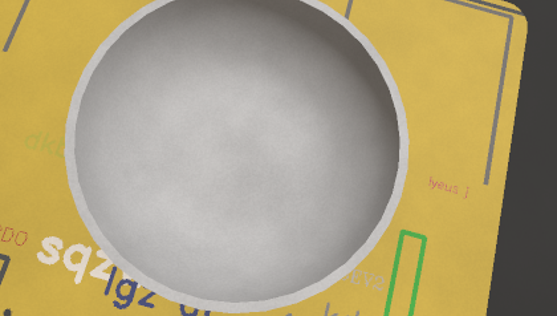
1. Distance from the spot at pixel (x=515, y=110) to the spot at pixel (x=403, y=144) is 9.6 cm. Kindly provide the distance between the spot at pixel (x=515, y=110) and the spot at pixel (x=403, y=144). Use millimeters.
96
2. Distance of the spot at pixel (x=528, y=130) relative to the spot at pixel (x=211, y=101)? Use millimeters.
174
